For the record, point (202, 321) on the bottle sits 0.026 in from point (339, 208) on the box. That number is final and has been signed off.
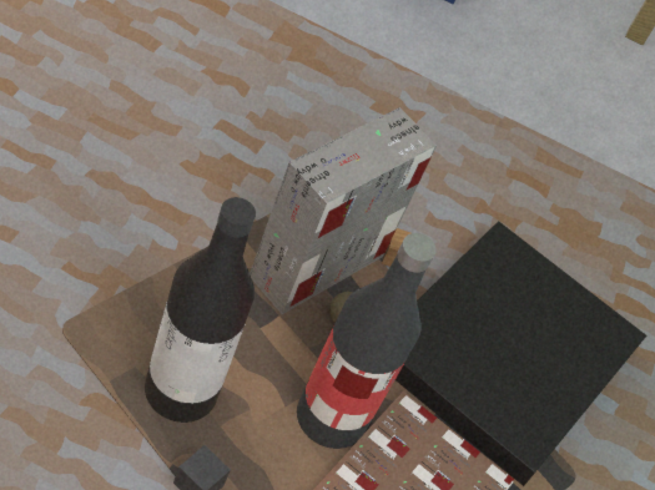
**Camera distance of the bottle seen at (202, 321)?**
I'd estimate 45.9 in.

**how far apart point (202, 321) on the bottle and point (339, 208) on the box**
Roughly 8.3 in. The 0.026 in figure must have the wrong number or unit.

